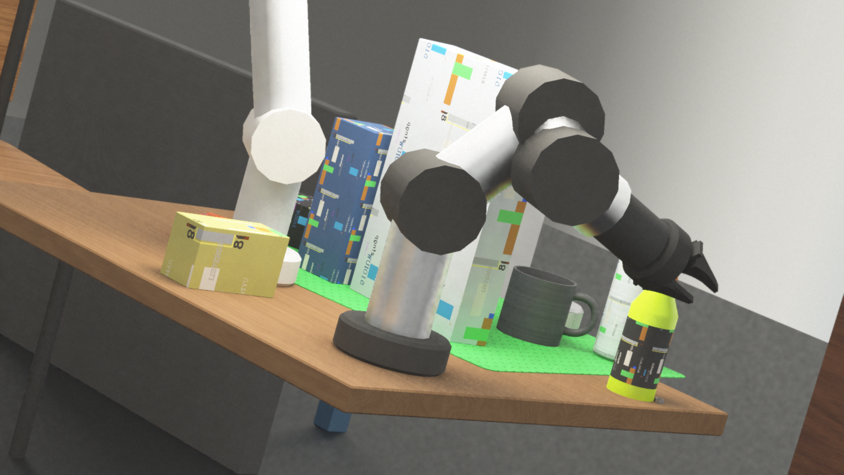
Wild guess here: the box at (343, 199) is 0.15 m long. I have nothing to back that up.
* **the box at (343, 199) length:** 0.2 m
